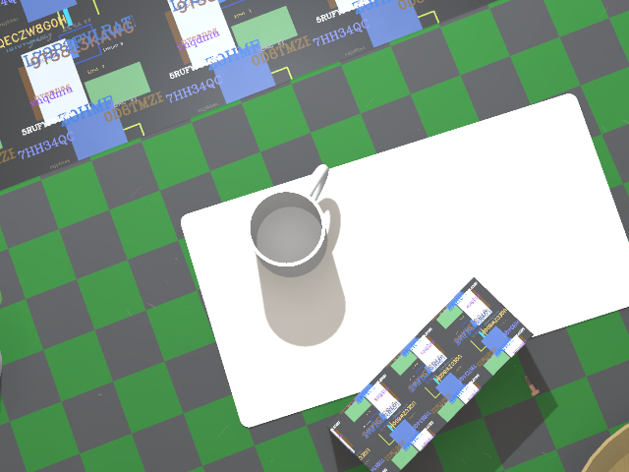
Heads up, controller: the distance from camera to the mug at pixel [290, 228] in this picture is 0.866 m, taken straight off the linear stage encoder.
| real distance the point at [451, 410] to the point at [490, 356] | 0.043 m. |
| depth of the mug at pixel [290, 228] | 0.866 m. |
